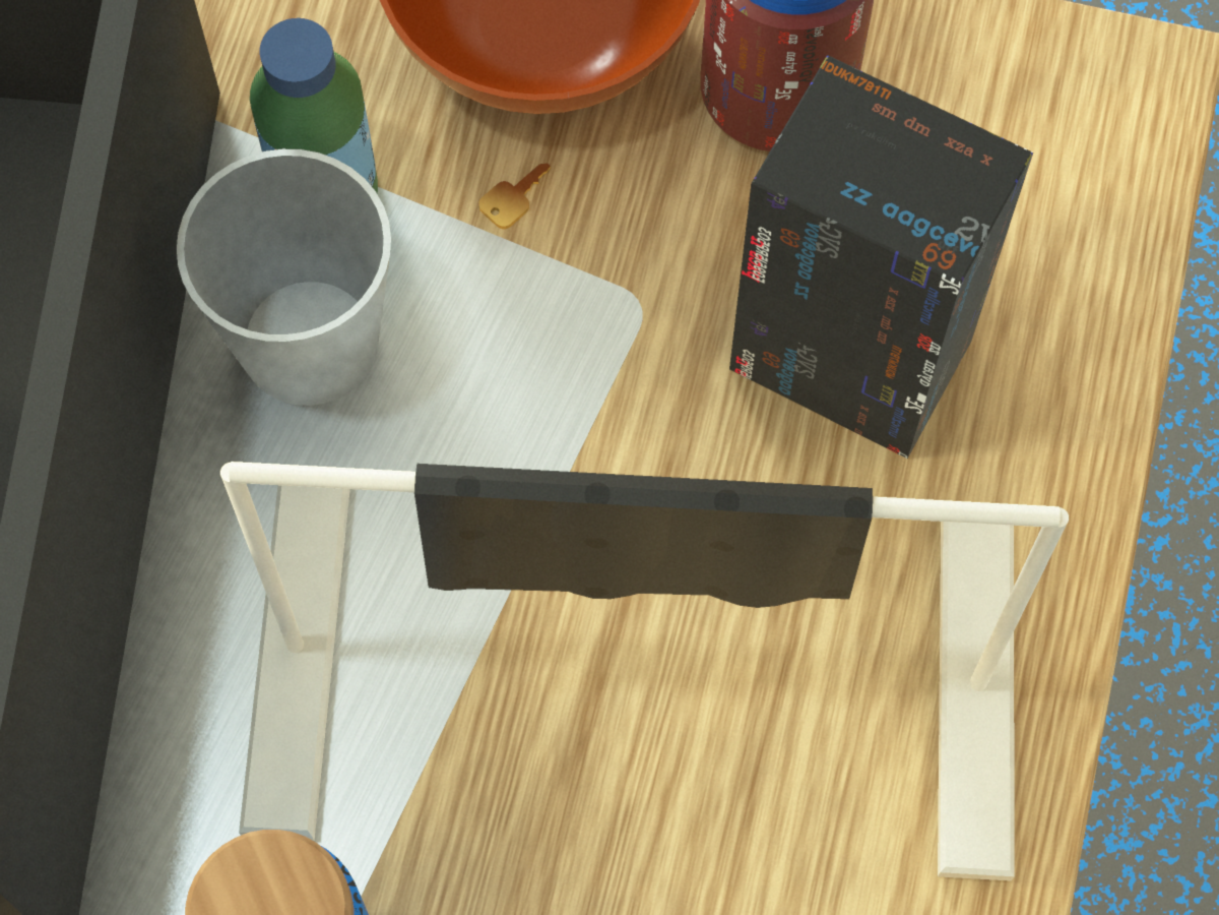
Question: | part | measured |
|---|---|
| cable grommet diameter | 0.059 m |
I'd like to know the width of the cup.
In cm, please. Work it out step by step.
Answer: Distance ~ 102.9 cm
Opposite edges: (216, 332), (383, 207)
Apparent size = sqrt((383 - 216)**2 + (332 - 207)**2) = 209 px
Focal length ~ 2540 px
True size = distance * apparent size / focal length = 102.9 * 209 / 2540 = 8.5 cm
